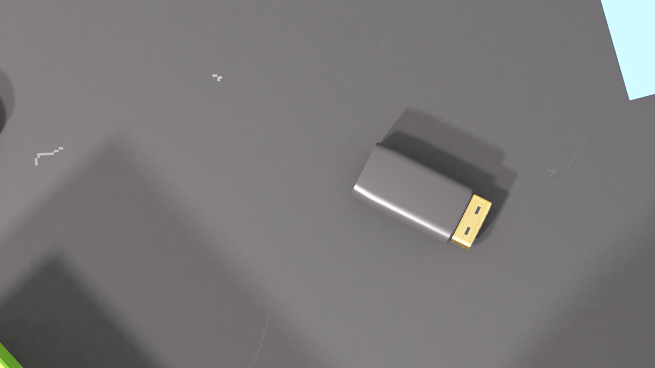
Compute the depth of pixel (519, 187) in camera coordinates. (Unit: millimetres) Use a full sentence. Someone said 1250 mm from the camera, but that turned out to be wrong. The range from the camera to pixel (519, 187) is 591 mm.
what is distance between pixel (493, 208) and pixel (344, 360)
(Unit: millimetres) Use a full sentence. Taking depth into account, pixel (493, 208) and pixel (344, 360) are 61 mm apart.
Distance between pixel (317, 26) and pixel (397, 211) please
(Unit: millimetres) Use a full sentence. The Euclidean distance from pixel (317, 26) to pixel (397, 211) measures 61 mm.
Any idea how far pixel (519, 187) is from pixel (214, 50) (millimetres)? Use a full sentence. Taking depth into account, pixel (519, 187) and pixel (214, 50) are 97 mm apart.
